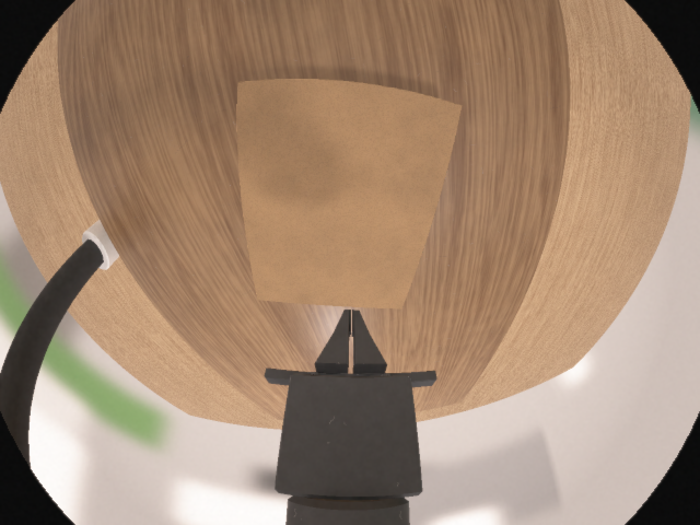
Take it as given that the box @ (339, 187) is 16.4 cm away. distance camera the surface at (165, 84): 12.6 cm
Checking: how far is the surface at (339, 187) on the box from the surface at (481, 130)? 14.5 cm
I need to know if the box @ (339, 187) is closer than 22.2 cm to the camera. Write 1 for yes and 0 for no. 1
